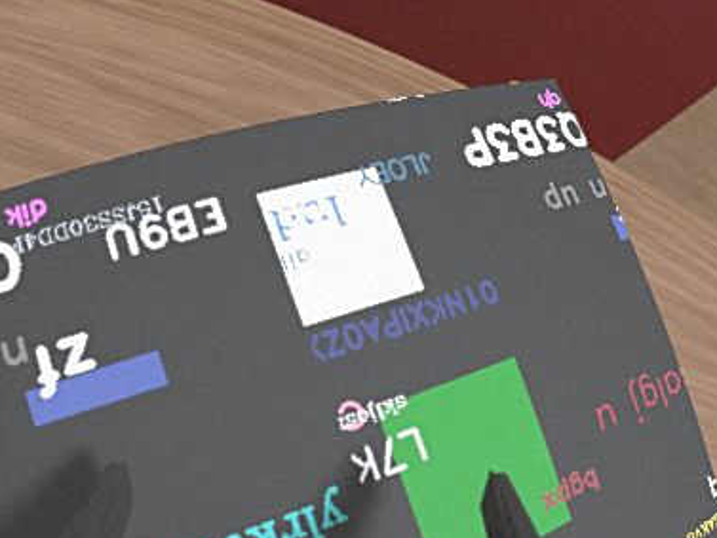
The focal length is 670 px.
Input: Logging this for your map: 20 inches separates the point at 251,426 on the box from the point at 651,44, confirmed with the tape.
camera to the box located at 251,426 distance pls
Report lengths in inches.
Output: 4.8 inches
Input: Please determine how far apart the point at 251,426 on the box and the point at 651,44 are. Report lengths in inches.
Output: 20 inches
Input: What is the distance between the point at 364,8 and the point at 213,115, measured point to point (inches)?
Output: 16.2 inches
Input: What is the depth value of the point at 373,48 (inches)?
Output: 8.9 inches
